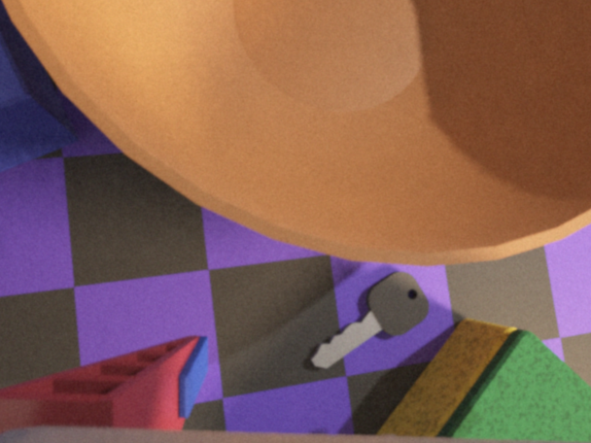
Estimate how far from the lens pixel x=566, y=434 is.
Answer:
13.9 centimeters
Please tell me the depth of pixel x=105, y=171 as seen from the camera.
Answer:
15.7 centimeters
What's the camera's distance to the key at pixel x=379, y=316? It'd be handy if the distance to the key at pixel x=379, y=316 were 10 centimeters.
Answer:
16.6 centimeters
